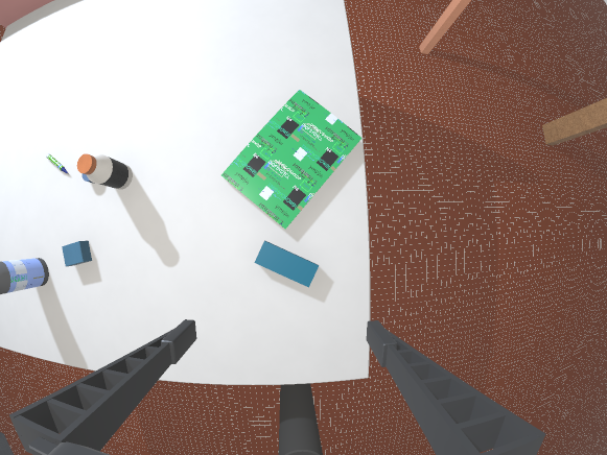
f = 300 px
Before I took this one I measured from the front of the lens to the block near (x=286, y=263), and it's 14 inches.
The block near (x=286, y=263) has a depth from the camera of 14 inches.
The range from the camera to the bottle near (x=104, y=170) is 11.6 inches.
